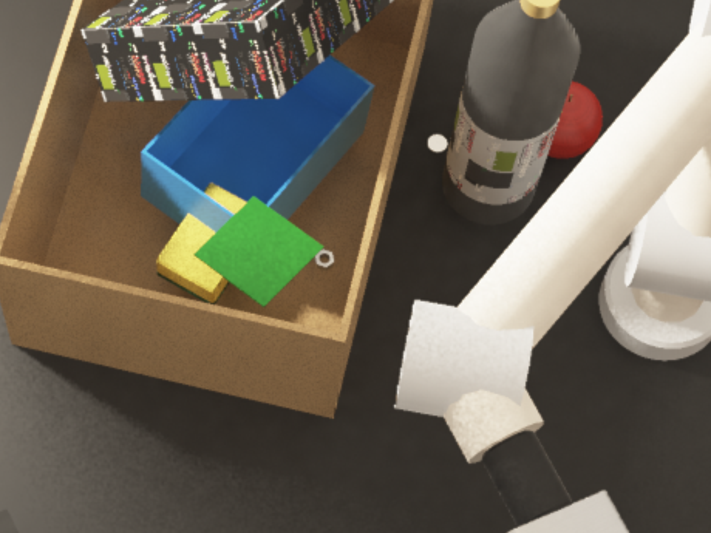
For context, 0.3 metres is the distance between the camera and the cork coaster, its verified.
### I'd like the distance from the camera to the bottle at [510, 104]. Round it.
1.5 metres.

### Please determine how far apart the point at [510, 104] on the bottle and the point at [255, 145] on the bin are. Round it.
0.3 metres.

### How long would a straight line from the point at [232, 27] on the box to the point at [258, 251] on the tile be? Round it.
0.2 metres.

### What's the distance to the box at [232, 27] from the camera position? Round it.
1.4 metres.

